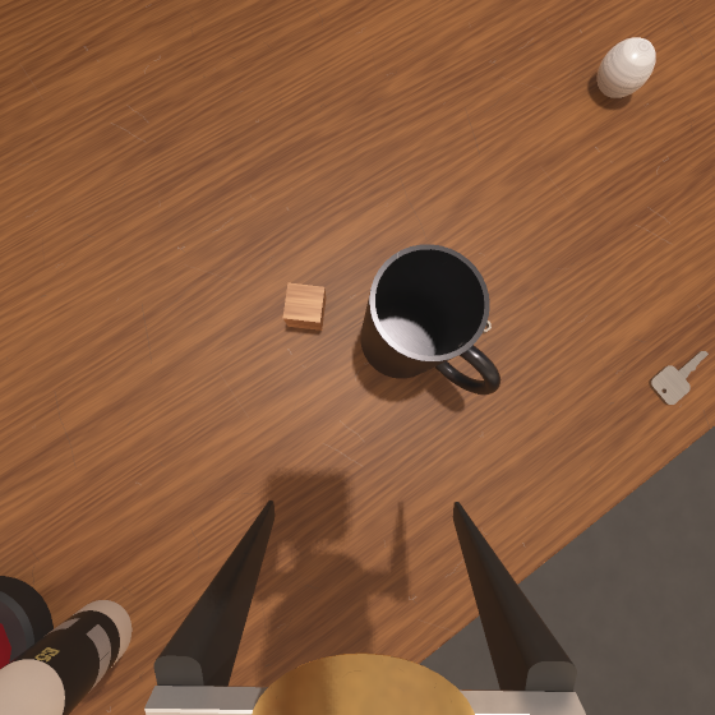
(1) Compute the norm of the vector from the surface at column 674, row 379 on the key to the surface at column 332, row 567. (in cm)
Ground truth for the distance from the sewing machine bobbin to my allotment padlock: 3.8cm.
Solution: 32cm
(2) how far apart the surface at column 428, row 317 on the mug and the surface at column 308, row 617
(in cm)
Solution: 25cm
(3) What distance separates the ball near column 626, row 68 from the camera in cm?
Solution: 32.1cm
